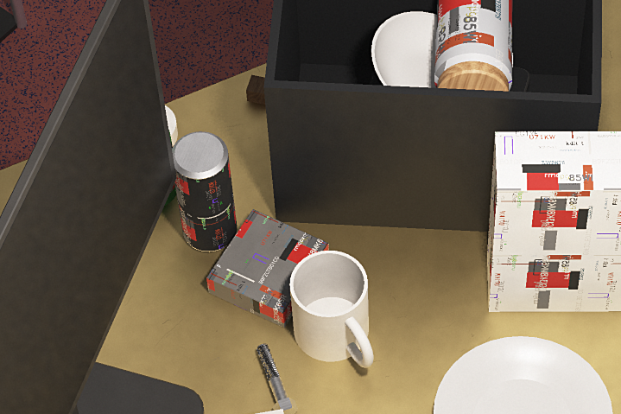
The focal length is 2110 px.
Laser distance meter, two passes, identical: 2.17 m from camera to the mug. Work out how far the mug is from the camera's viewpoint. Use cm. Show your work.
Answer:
Distance = 217.0 cm (as stated)
Answer: 217.0 cm
